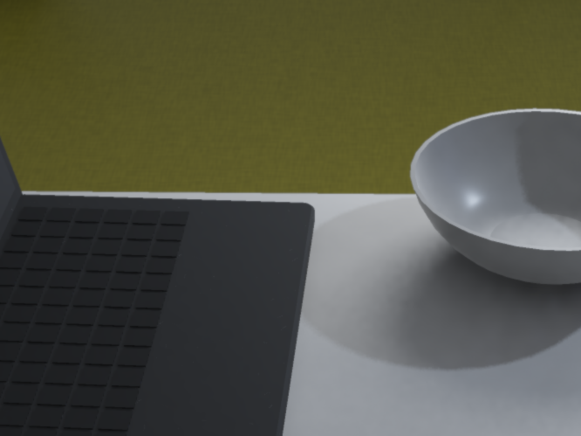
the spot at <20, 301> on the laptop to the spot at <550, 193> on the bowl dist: 36 centimetres.
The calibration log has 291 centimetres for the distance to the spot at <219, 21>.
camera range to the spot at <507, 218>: 106 centimetres.
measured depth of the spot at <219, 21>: 291 centimetres.
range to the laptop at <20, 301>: 97 centimetres.
